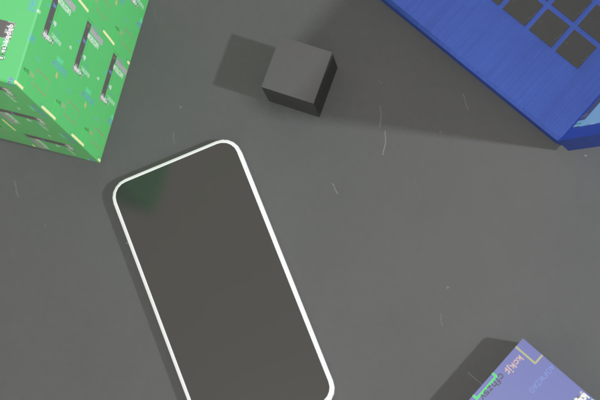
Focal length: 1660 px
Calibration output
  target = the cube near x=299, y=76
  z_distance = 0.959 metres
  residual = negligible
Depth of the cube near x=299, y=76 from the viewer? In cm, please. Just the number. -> 95.9
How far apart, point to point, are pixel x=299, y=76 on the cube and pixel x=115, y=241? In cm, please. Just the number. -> 14.8
